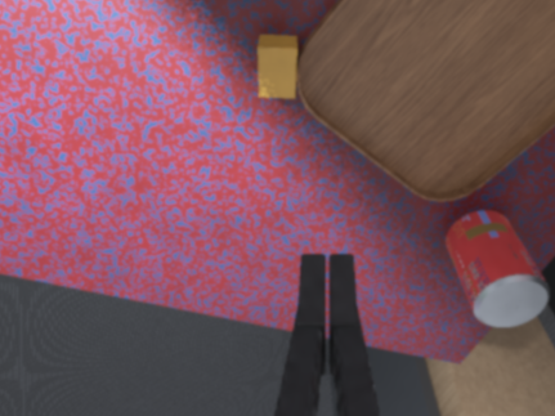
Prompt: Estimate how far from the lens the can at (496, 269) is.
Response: About 16.6 in

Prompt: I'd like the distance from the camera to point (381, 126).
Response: About 17.2 in

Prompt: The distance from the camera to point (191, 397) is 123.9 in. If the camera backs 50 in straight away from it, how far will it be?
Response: 173.9 in

